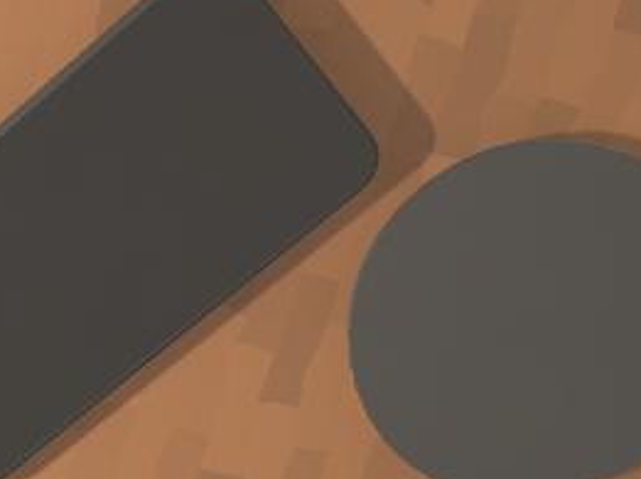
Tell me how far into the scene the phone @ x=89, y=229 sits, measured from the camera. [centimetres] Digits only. 30.4
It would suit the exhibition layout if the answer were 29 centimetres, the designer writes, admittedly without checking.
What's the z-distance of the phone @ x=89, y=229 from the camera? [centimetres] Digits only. 30.4
